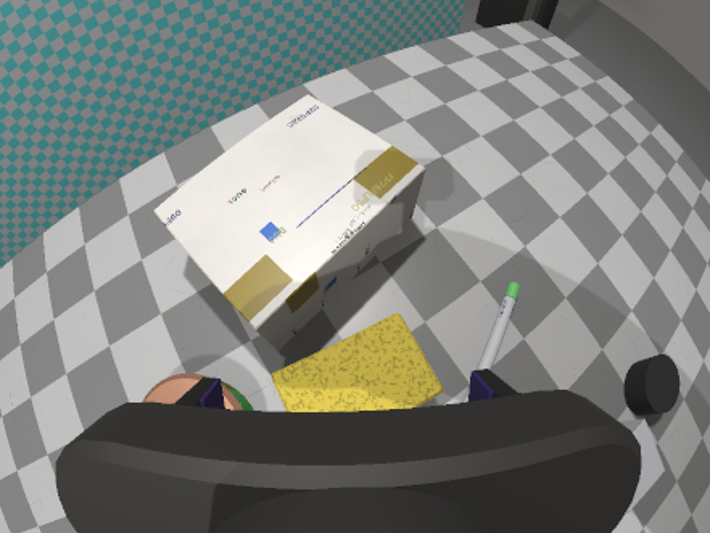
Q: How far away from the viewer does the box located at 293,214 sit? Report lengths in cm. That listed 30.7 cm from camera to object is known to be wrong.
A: 21.3 centimeters
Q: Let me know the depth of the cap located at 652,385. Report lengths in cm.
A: 20.4 centimeters
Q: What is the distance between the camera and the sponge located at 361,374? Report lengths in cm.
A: 21 centimeters
